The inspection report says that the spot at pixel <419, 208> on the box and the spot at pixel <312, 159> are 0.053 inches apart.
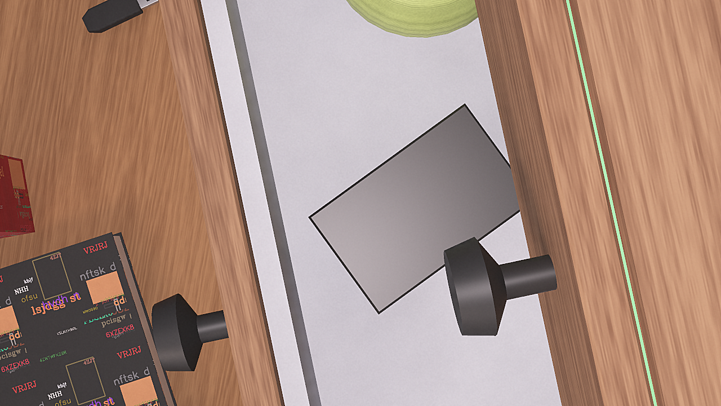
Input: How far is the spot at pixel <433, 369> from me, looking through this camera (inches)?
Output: ~16 inches.
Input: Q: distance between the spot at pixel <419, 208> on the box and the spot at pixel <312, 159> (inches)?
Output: That 0.053 inches doesn't fit this picture. I'd estimate 2.1 inches.
